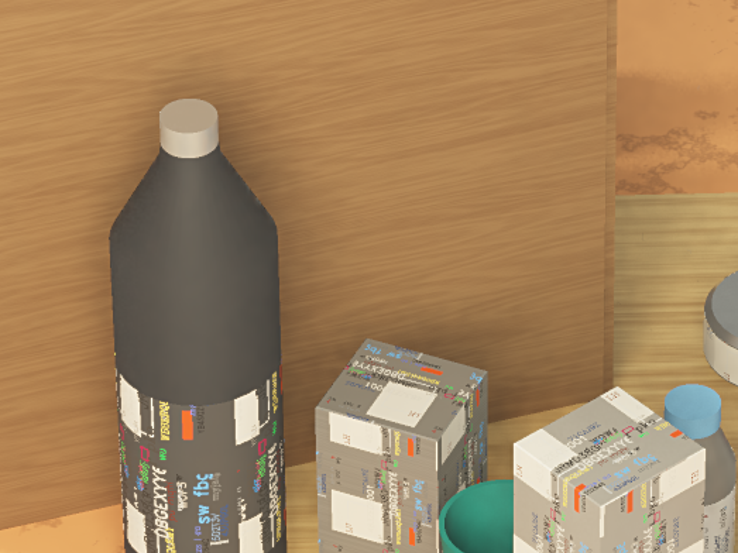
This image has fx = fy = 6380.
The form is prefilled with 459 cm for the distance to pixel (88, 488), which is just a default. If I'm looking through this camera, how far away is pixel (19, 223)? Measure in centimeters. 337
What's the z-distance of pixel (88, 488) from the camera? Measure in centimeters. 350
